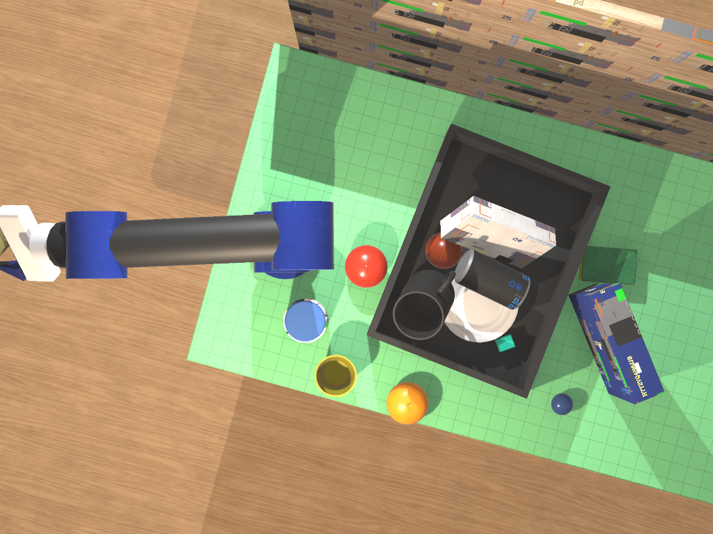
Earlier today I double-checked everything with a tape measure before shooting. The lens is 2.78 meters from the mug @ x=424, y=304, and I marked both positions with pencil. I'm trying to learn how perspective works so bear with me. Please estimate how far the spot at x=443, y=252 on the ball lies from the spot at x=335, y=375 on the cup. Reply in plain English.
Straight-line distance, the spot at x=443, y=252 on the ball to the spot at x=335, y=375 on the cup: 0.3 meters.
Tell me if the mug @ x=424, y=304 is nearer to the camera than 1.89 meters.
no
